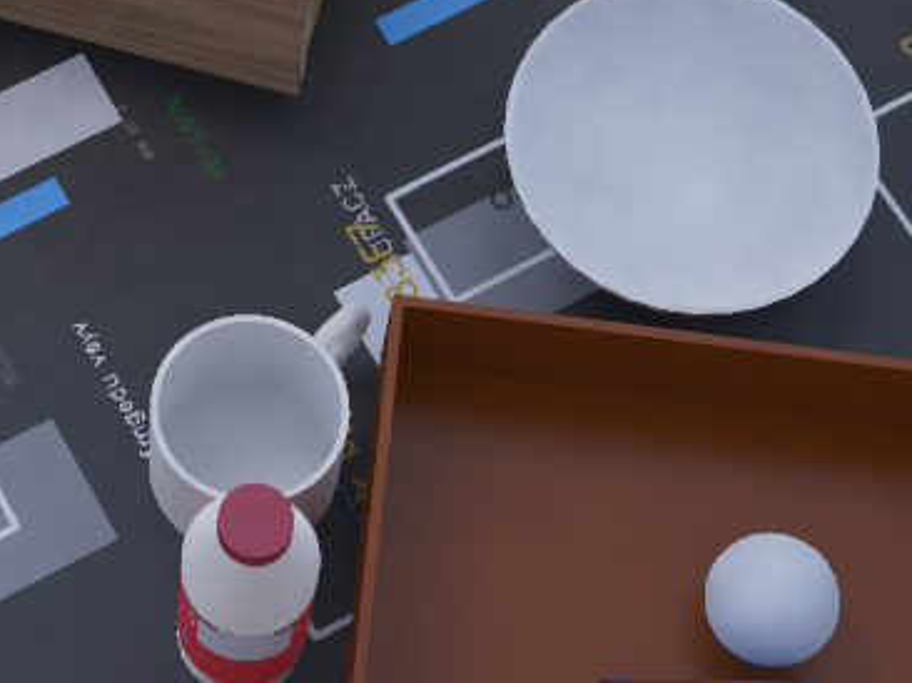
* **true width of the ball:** 5.5 centimeters
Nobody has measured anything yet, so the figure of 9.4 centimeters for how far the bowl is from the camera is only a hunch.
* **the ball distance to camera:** 126 centimeters
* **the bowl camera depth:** 141 centimeters
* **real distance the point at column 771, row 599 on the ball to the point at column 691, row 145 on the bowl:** 24 centimeters
